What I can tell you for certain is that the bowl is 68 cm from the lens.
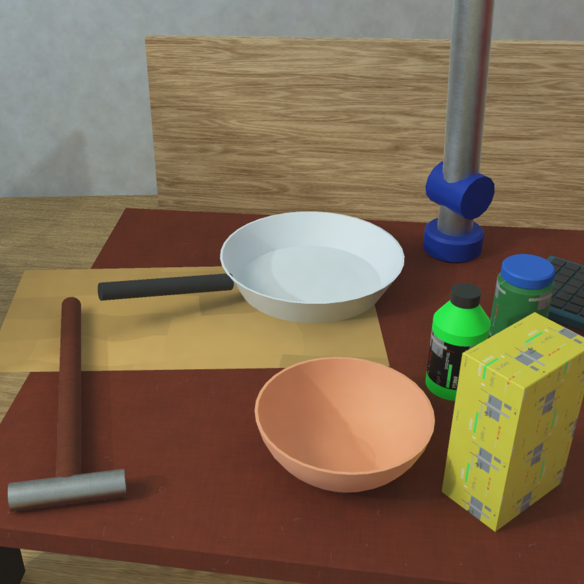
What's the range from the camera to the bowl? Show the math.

Distance from the camera = 68.0 cm, as given
So the depth is 68.0 cm.
